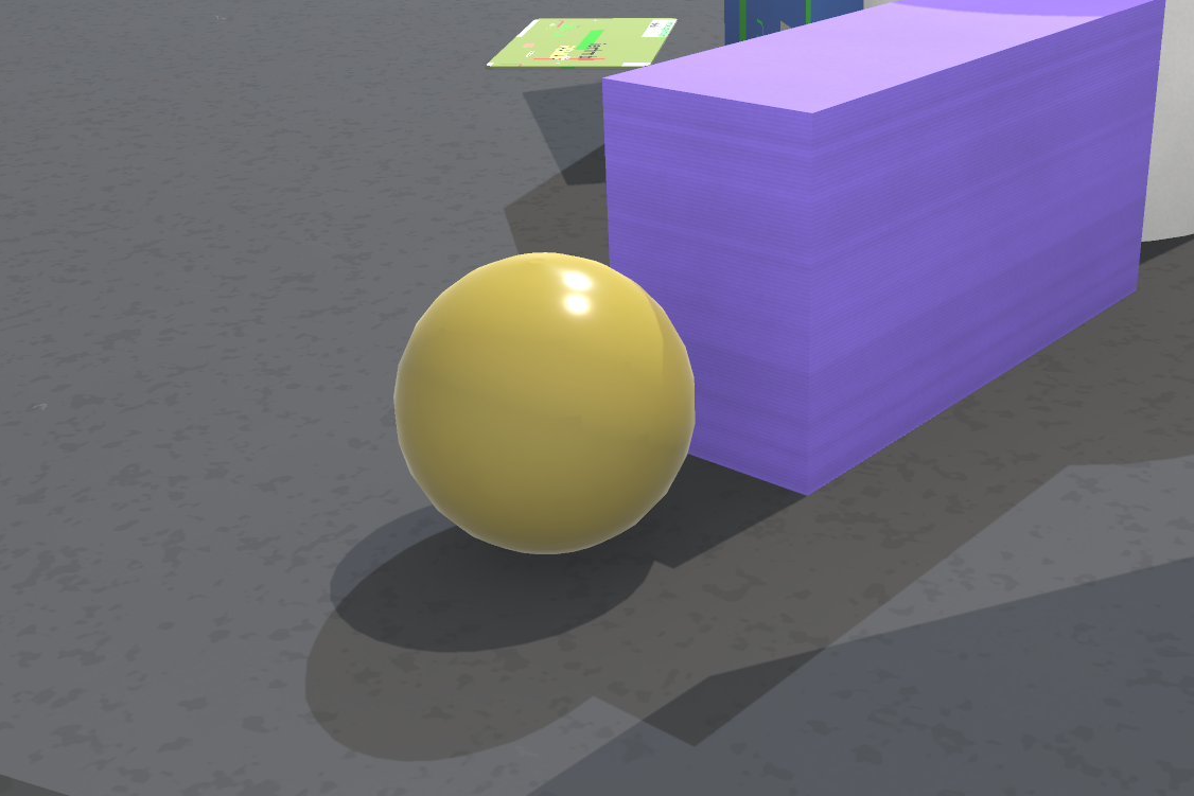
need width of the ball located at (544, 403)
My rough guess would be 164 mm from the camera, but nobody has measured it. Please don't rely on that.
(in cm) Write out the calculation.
Distance from the camera ≈ 19.5 cm
Opposite edges: (394, 403), (694, 403)
Span in the image = 694 − 394 = 300 px
Focal length ≈ 1530 px
Real span = distance from the camera × span in the image / focal length = 19.5 × 300 / 1530 = 3.8 cm
